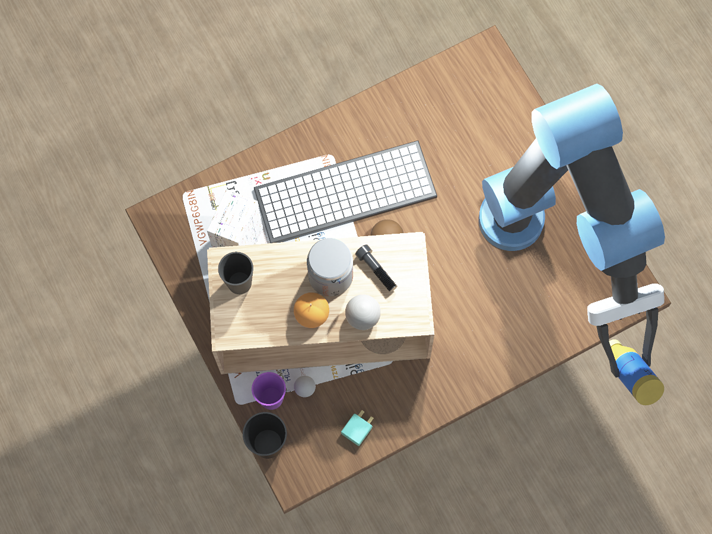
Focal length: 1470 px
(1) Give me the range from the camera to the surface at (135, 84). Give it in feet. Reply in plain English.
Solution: Along the camera's viewing axis, the surface at (135, 84) is 13.6 feet out.
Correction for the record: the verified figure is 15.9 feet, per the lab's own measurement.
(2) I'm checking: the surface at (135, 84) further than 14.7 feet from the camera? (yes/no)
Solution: yes
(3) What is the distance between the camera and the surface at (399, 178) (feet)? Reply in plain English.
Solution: The scene depth at the surface at (399, 178) is 11.7 feet.
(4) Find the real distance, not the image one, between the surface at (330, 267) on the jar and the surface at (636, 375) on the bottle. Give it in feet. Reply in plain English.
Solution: Straight-line distance, the surface at (330, 267) on the jar to the surface at (636, 375) on the bottle: 2.2 feet.
